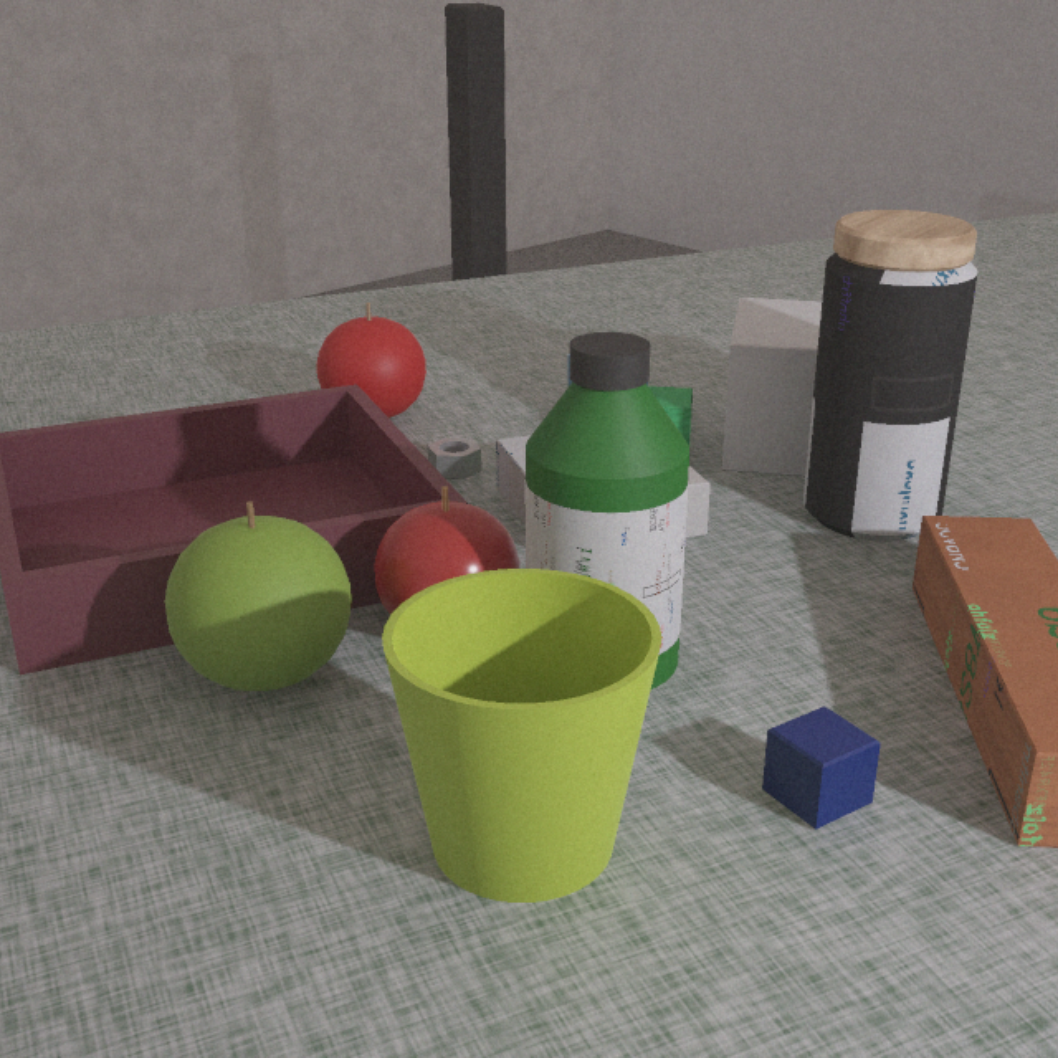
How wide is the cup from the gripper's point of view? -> roughly 73mm
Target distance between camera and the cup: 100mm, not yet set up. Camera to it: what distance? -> Estimated at 381mm.
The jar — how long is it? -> I'd say 155mm.
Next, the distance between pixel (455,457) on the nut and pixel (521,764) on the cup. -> Roughly 347mm.
